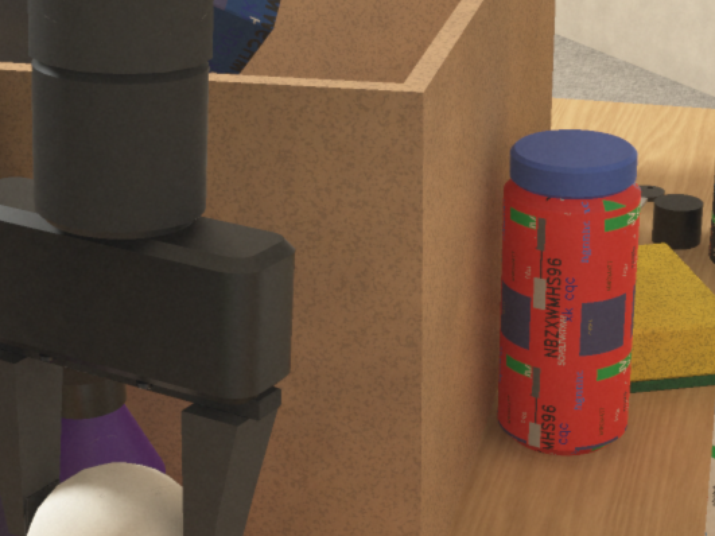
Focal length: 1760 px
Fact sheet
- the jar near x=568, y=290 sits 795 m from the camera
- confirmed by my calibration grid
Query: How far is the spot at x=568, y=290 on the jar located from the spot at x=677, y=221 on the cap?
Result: My estimate is 285 millimetres.
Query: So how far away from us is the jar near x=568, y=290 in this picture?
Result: That 795 m doesn't fit this picture. I'd estimate 795 millimetres.
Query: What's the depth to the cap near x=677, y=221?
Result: The depth is 1061 millimetres.
